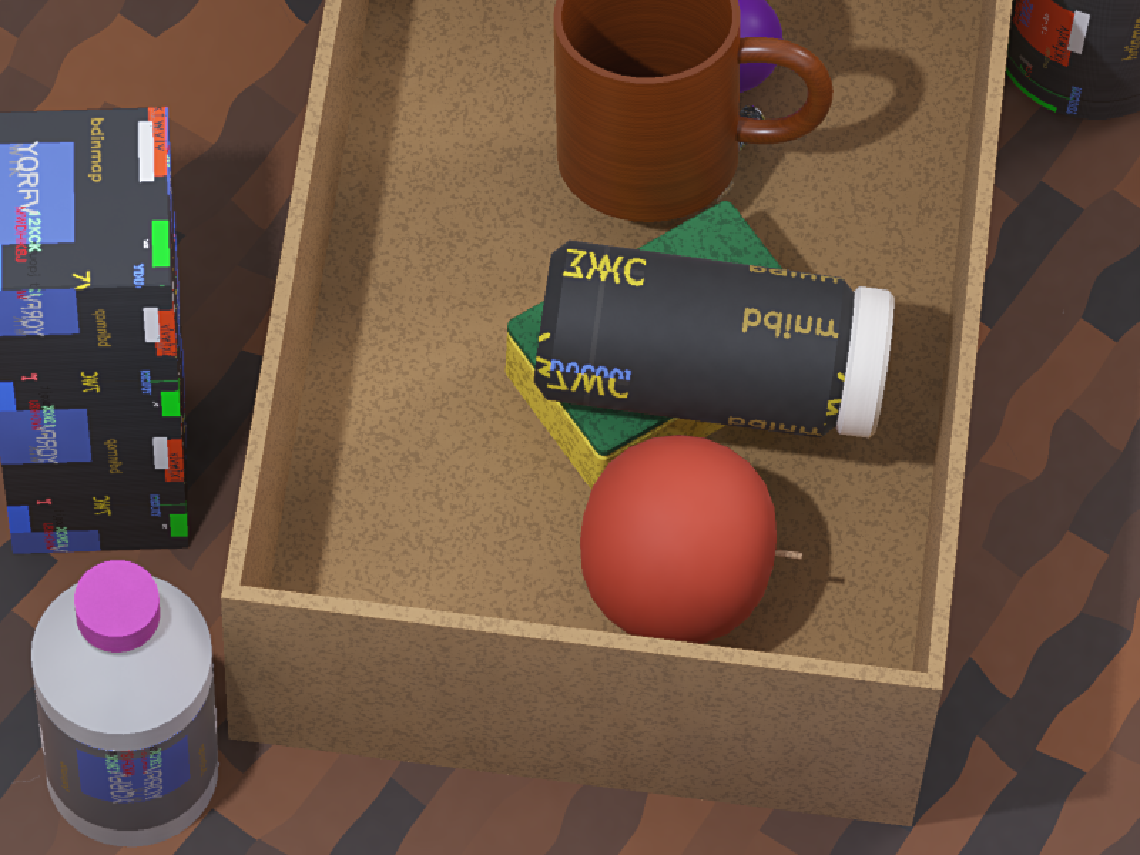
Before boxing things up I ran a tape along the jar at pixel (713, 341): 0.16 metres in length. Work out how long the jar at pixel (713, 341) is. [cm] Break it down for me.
Real size = 16.0 cm, as given
Answer: 16.0 cm
